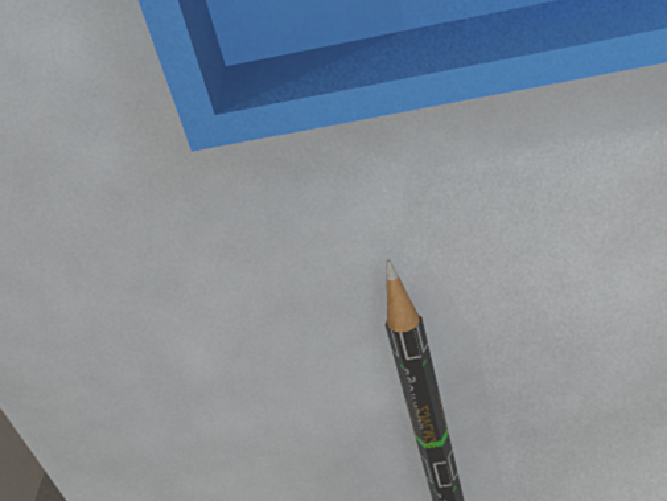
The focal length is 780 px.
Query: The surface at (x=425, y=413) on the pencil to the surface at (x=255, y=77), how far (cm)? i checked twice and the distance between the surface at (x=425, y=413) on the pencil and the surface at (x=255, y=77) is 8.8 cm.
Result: Straight line: 8.8 cm.
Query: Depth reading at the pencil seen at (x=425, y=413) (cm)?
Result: Depth: 17.5 cm.
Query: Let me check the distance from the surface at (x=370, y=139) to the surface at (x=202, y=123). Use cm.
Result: Straight line: 3.6 cm.
